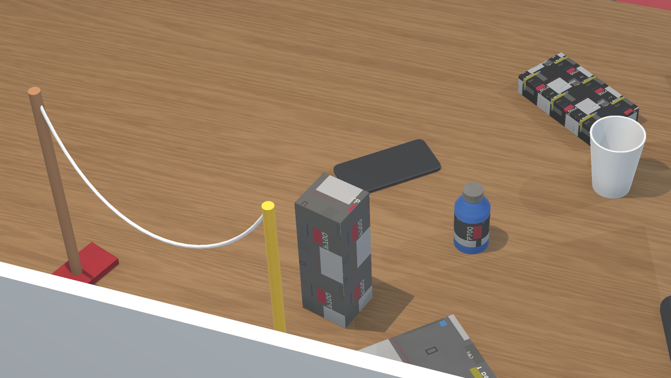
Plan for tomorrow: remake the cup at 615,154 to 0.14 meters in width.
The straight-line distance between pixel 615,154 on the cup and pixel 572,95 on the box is 0.22 meters.
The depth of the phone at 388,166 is 2.25 meters.
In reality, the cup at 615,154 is 0.07 meters wide.
